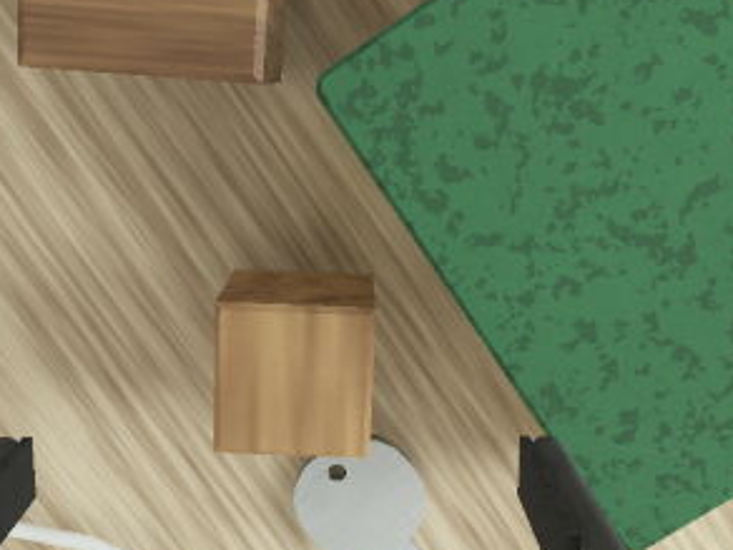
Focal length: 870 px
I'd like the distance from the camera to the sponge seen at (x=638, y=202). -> Estimated at 13.9 cm.
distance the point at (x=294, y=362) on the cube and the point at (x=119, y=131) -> Close to 6.1 cm.
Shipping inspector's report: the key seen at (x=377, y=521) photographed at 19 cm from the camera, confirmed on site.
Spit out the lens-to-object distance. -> Based on your figure, 19 cm.
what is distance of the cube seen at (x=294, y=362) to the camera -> That's 15.5 cm.
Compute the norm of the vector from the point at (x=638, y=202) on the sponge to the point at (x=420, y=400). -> I get 6.9 cm.
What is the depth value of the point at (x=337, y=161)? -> 17.6 cm.
